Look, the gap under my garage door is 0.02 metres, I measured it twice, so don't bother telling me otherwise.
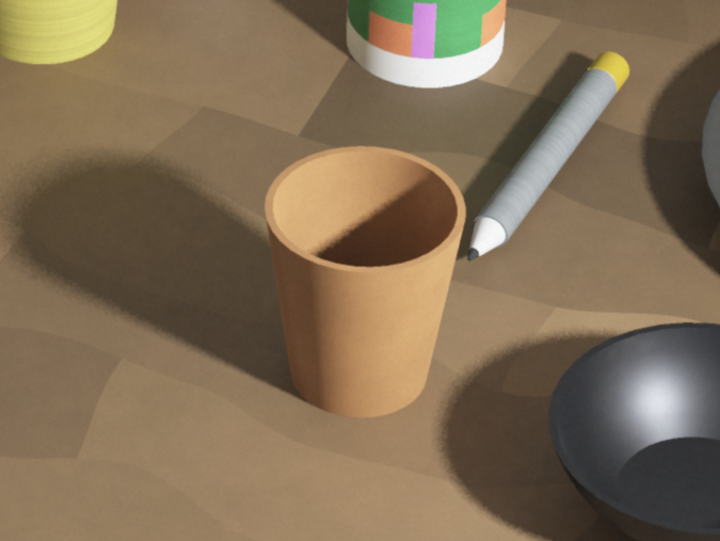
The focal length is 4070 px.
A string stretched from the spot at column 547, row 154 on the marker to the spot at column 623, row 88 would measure 0.08 metres.
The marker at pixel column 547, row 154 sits 1.65 metres from the camera.
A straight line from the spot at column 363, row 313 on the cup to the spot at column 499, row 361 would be 0.09 metres long.
